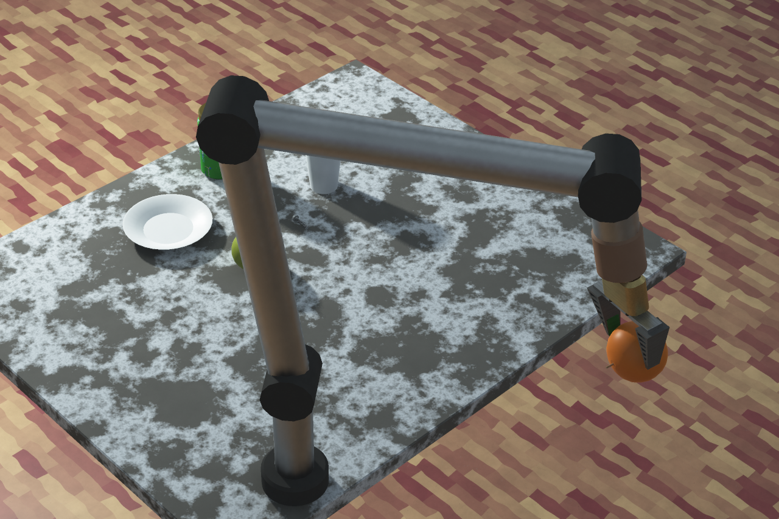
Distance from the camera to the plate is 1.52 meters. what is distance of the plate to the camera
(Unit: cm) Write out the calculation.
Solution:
Depth: about 152.0 cm (given)
There's nothing to calculate: the depth is 152.0 cm.
